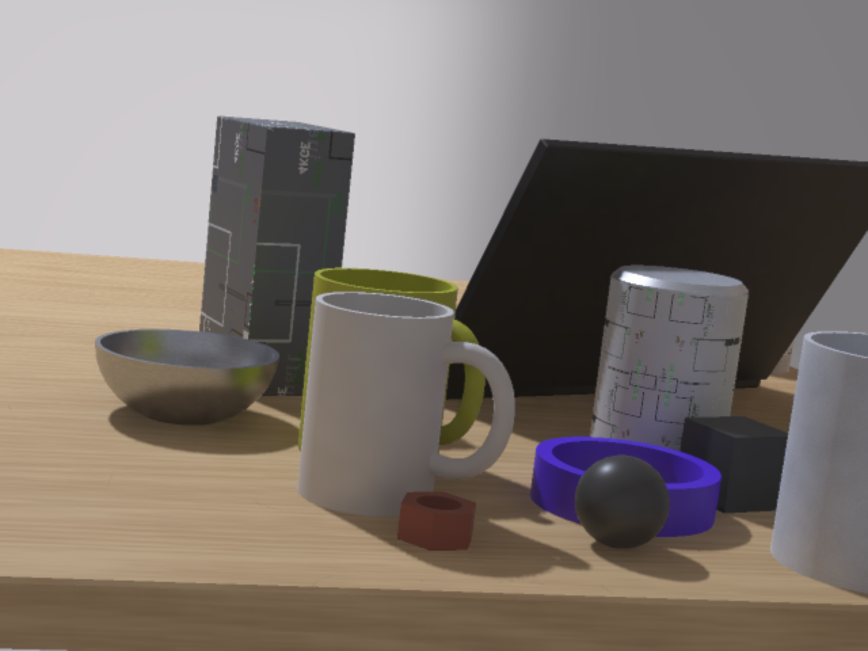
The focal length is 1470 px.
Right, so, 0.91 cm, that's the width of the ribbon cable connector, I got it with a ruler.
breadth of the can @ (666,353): 7.2 cm
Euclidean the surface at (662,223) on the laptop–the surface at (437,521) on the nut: 35.1 cm
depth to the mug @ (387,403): 68.3 cm
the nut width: 3.2 cm
